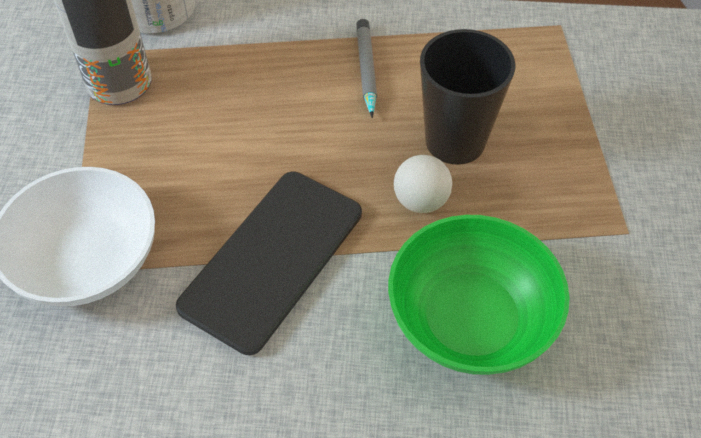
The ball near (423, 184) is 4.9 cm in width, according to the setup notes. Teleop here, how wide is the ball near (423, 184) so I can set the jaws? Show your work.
Real span = 4.9 cm (from the question)
No estimate is needed, so the answer is 4.9 cm.
